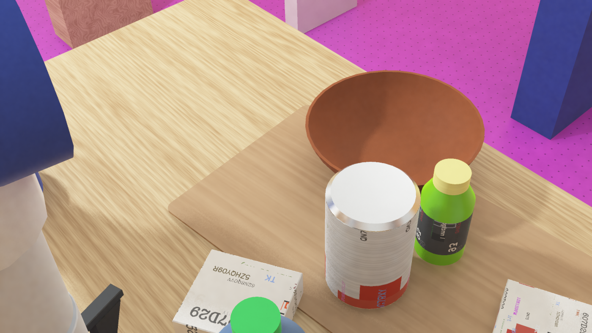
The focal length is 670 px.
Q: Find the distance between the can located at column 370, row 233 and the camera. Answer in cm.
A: The depth is 49.8 cm.
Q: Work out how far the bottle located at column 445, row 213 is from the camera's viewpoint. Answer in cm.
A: Maybe 55.6 cm.
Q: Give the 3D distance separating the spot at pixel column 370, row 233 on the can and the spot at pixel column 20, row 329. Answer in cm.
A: That's roughly 26.4 cm.
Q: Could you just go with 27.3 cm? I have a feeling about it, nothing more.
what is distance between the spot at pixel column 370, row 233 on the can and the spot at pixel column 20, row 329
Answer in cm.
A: About 26.4 cm.
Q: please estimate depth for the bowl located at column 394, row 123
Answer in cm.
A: 73.5 cm or so.
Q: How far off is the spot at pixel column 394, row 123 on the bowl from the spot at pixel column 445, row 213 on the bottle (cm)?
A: approx 20 cm
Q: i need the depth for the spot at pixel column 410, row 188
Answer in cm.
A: About 52 cm.
